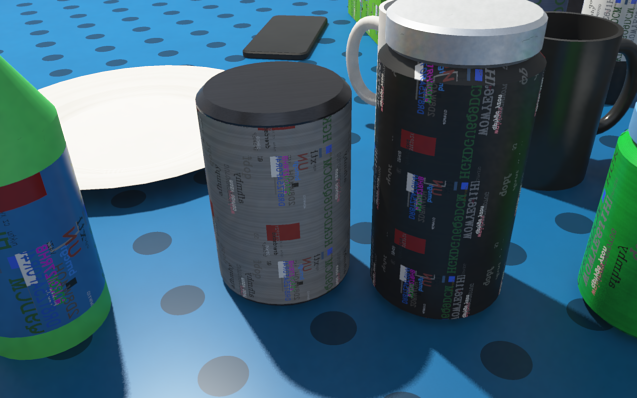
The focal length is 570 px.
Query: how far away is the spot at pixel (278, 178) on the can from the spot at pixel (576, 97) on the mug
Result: 211 mm
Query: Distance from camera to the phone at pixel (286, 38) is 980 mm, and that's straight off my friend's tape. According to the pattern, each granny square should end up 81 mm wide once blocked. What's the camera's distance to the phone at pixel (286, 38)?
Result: 980 mm
